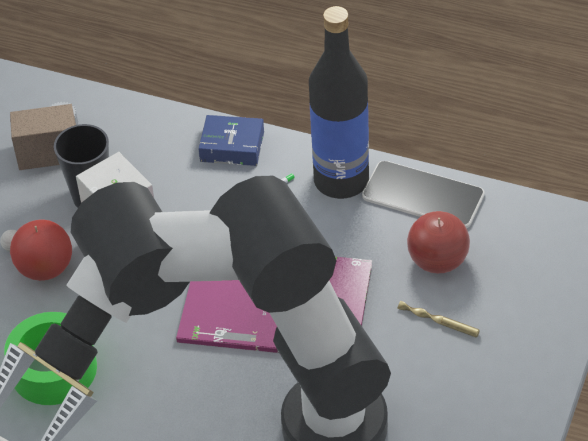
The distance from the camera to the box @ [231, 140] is 8 feet.
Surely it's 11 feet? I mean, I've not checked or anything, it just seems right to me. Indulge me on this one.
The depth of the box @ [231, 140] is 8 feet.
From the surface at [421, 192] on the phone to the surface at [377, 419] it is 1.3 feet.
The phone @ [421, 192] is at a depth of 7.8 feet.
